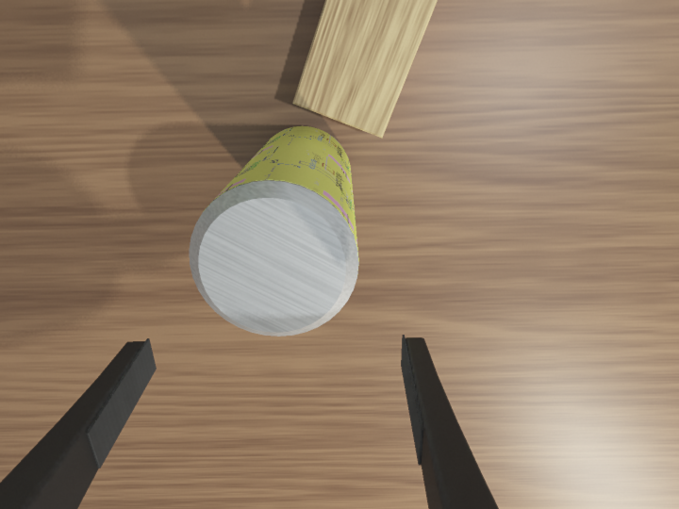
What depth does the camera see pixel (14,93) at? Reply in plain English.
The distance from the camera to pixel (14,93) is 25 centimetres.

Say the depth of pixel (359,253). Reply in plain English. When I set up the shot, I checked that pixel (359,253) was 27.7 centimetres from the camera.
Measured from the camera, pixel (359,253) is 27.7 centimetres away.

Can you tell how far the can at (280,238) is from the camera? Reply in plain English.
Seen from the camera, the can at (280,238) lies at a depth of 13.4 centimetres.

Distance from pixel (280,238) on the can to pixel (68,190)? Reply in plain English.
The Euclidean distance from pixel (280,238) on the can to pixel (68,190) measures 19 centimetres.

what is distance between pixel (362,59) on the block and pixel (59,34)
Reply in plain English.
From pixel (362,59) on the block to pixel (59,34) it is 15.3 centimetres.

